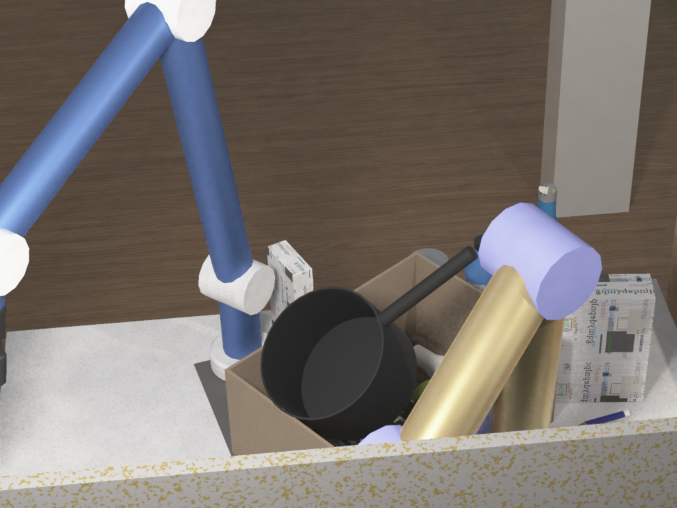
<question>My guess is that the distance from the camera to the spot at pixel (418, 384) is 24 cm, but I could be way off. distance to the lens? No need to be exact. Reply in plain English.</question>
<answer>The depth of the spot at pixel (418, 384) is 251 cm.</answer>
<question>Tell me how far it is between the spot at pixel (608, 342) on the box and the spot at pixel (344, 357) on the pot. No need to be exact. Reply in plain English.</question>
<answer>The Euclidean distance from the spot at pixel (608, 342) on the box to the spot at pixel (344, 357) on the pot measures 41 cm.</answer>
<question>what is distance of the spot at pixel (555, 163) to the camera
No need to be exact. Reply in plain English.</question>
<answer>Relative to the camera, the spot at pixel (555, 163) sits at a depth of 403 cm.</answer>
